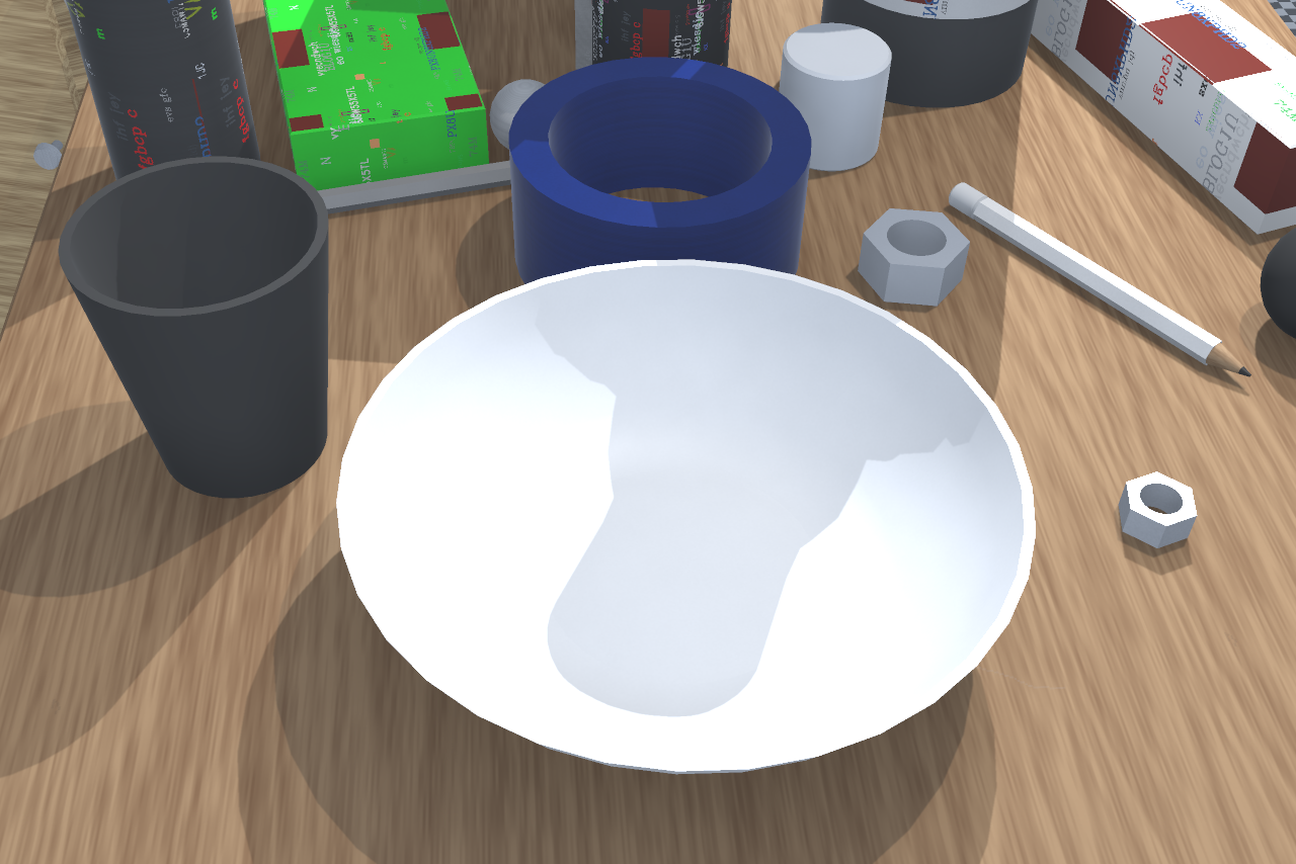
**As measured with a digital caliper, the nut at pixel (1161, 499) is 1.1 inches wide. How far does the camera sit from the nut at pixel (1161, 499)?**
It's 22.8 inches away.

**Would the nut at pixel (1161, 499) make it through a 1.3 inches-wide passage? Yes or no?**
Yes.

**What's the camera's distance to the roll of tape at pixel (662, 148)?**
Depth: 28.1 inches.

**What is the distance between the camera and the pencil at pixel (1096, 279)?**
It's 26.3 inches away.

